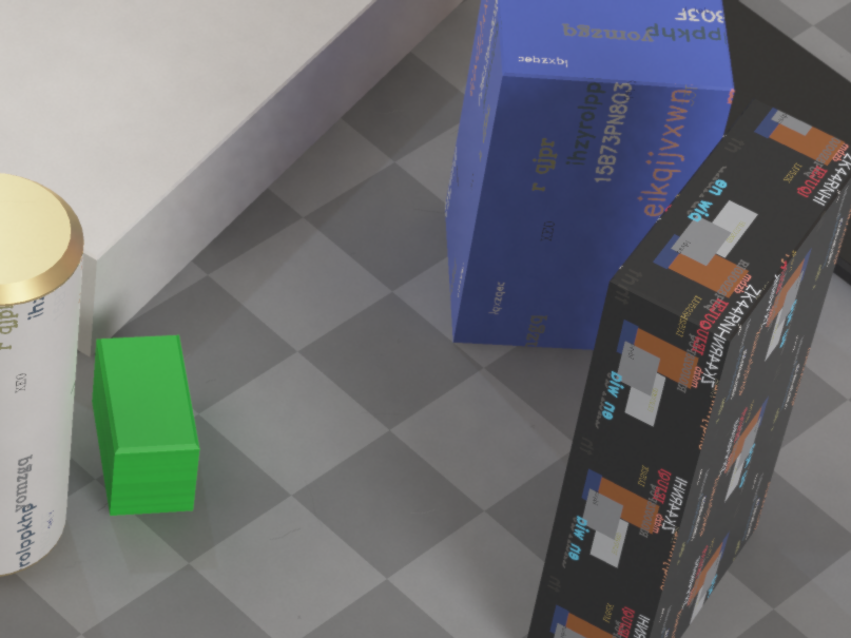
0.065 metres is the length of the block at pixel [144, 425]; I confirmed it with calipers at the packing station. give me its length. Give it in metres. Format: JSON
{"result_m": 0.065}

